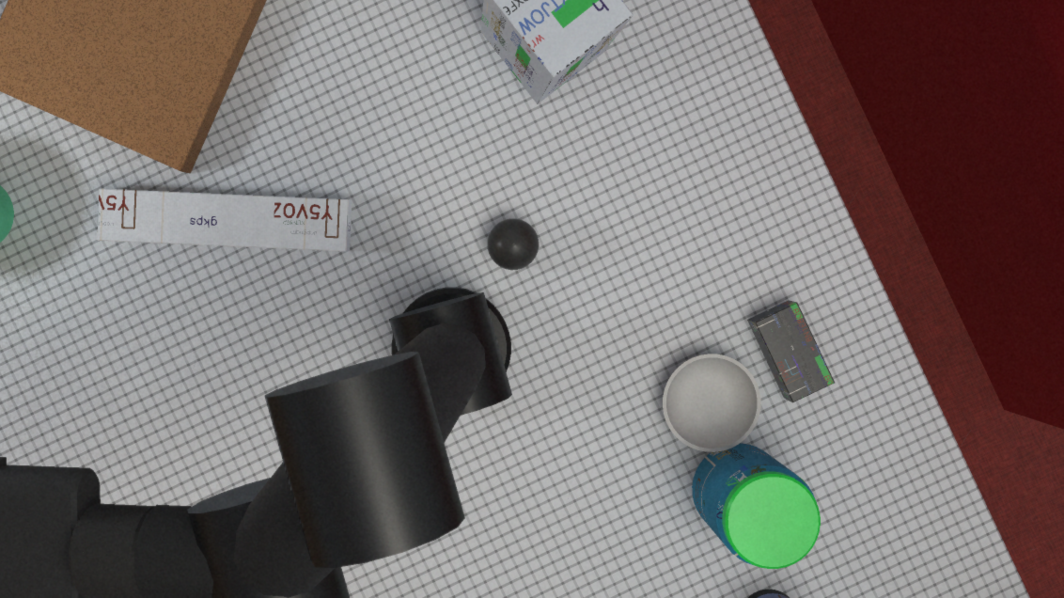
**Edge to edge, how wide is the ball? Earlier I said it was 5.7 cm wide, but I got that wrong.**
4.1 cm

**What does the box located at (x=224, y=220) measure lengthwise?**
20.5 cm

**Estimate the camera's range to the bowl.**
117.3 cm

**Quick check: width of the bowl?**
7.9 cm

